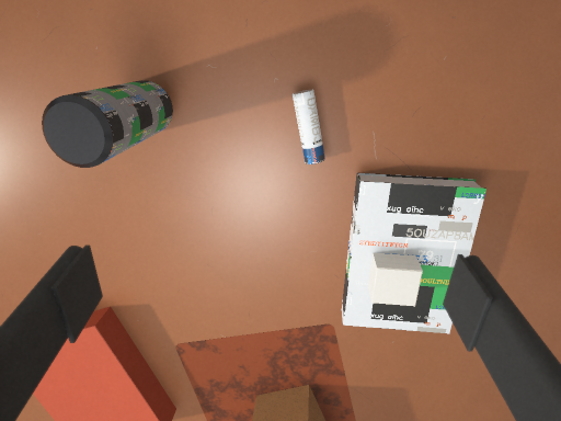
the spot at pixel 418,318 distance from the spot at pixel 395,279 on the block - 3.4 inches
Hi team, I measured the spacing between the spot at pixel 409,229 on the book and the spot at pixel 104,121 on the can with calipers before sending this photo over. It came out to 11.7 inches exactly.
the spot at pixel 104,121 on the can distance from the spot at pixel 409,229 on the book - 11.7 inches
